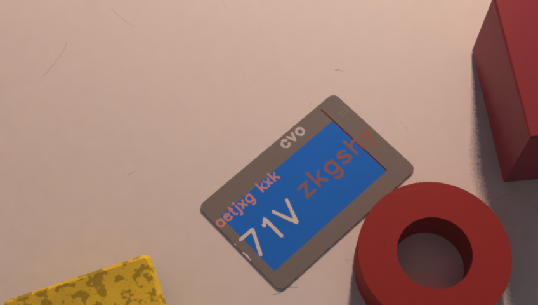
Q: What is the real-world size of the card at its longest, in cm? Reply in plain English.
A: My estimate is 8.6 centimetres.
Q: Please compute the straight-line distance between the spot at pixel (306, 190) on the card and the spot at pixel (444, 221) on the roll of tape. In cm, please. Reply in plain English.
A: About 6.4 centimetres, straight-line.
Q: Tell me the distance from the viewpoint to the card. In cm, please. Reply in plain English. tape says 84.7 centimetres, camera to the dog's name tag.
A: Close to 43.5 centimetres.
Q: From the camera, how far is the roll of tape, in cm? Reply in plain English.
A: The depth is 41.3 centimetres.
